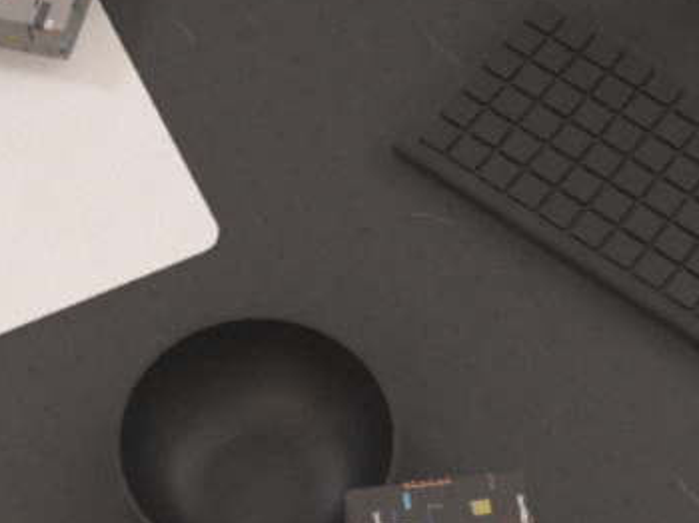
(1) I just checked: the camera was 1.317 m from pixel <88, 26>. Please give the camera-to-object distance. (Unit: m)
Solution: 1.317 m.
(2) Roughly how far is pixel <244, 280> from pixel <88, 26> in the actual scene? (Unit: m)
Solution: 0.18 m.
